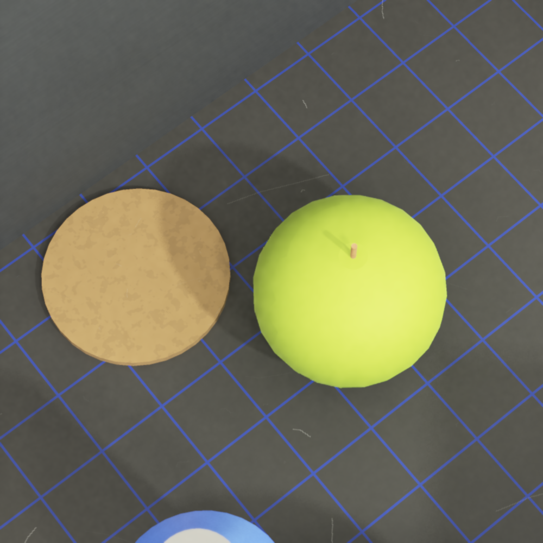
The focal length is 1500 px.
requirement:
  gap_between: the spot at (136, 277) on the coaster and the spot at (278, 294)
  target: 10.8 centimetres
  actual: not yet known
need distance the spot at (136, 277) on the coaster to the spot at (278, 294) approx. 9.4 centimetres
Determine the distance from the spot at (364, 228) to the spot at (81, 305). approx. 14.4 centimetres
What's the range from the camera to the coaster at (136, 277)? approx. 68.6 centimetres
